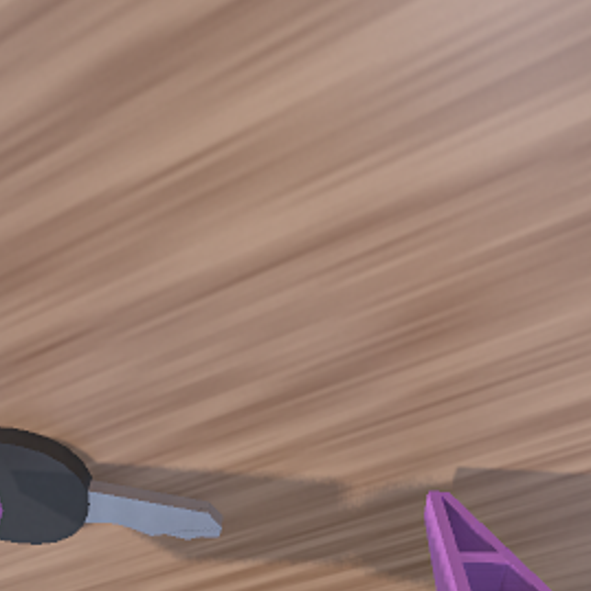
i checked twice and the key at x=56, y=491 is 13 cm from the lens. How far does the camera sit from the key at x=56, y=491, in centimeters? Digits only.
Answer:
13
